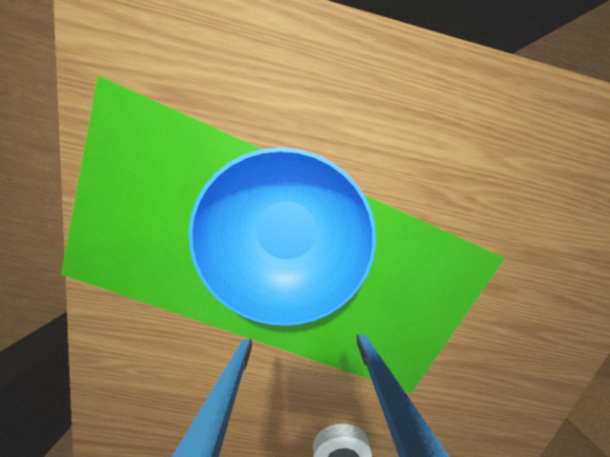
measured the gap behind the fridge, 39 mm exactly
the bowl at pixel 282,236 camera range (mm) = 268
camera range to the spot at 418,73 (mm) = 231
